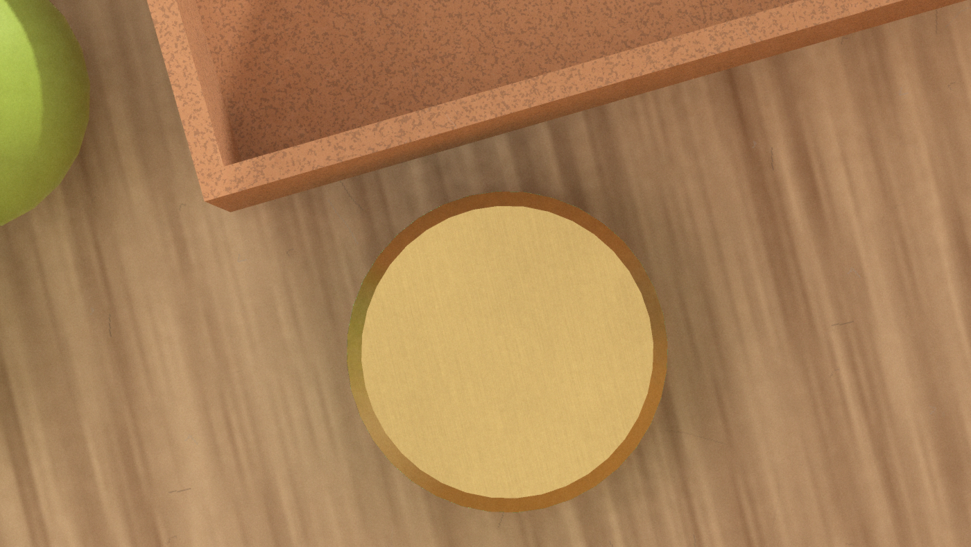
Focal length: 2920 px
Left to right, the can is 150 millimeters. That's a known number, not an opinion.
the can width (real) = 150 millimeters.
